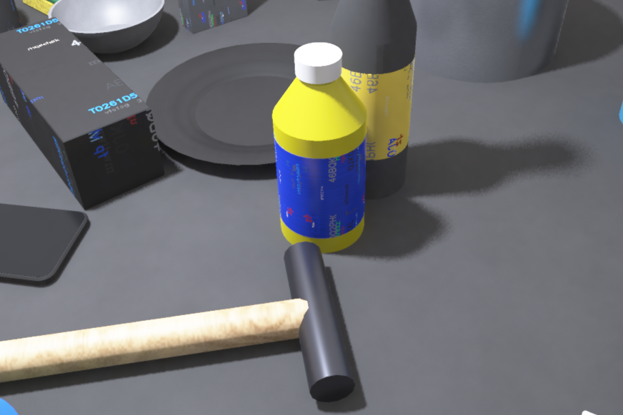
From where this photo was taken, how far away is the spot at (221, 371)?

Looks like 43 centimeters.

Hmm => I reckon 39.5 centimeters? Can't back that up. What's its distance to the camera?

Depth: 43 centimeters.

